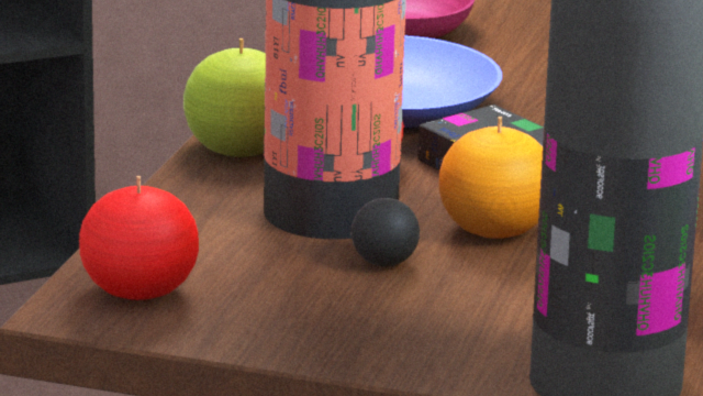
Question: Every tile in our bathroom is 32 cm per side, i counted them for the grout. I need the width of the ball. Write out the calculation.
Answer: Depth ≈ 155.5 cm
Edges: (352, 232), (419, 232)
Span in pixels = 419 - 352 = 67 px
Focal length ≈ 2520 px
Physical span = depth × span in pixels / focal length = 155.5 × 67 / 2520 = 4.1 cm
